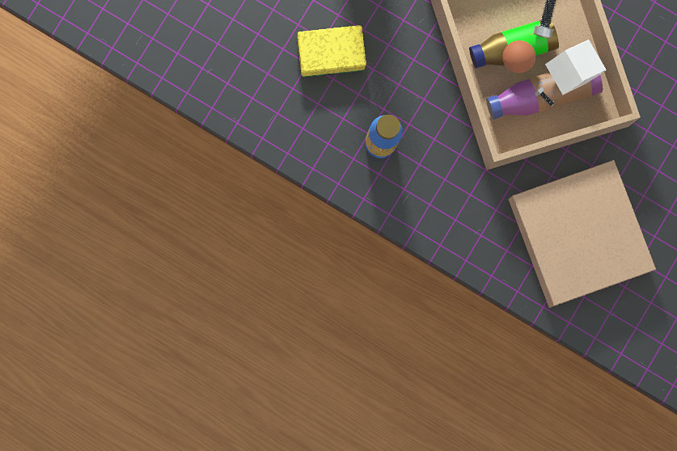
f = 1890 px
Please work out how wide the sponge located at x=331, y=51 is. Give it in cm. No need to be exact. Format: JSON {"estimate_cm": 6}
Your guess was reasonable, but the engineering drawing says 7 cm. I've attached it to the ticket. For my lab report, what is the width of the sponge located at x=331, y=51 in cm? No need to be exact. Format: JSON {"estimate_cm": 7}
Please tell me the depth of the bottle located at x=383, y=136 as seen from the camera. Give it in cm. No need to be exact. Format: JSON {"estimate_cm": 276}
